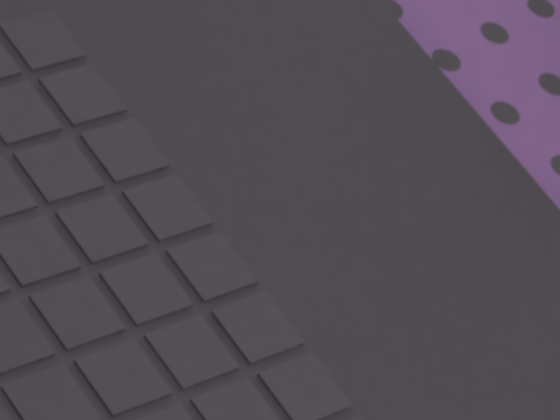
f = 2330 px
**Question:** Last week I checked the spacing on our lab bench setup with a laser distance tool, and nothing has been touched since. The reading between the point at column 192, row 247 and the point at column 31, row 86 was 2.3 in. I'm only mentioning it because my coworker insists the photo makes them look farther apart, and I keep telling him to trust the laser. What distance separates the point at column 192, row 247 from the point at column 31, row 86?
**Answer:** 2.3 in

